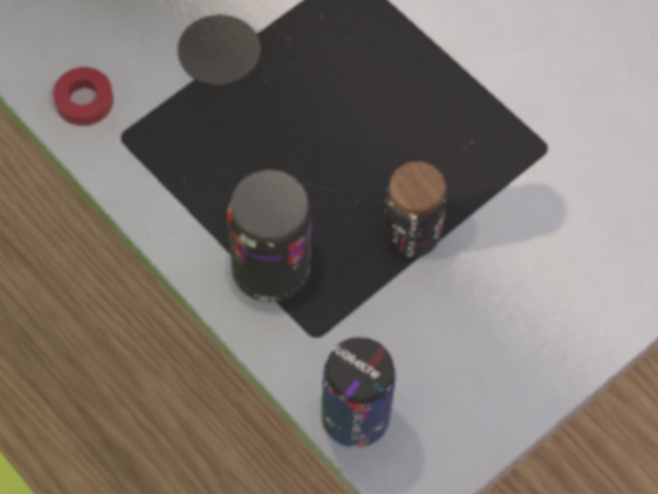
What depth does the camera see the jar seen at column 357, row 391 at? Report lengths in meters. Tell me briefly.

That's 1.6 meters.

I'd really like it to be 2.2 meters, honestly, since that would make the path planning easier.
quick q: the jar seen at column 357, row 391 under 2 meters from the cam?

Yes

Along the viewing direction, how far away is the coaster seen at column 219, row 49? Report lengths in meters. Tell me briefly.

The coaster seen at column 219, row 49 sits about 1.9 meters away.

